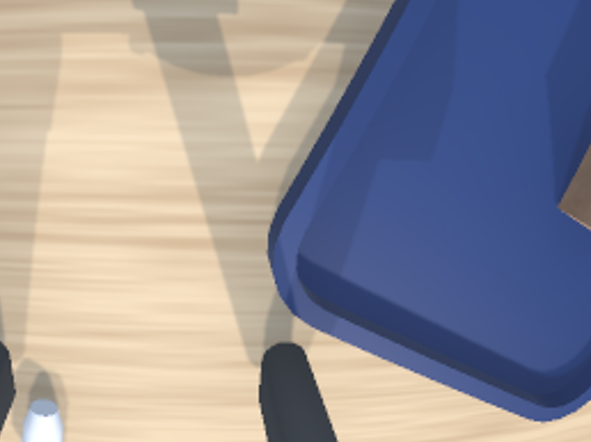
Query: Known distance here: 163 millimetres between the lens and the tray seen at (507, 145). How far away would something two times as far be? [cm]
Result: 32.6 cm
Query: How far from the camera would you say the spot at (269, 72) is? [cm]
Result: 14.8 cm
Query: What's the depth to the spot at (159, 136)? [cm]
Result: 14.8 cm
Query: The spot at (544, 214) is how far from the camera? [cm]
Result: 17.3 cm
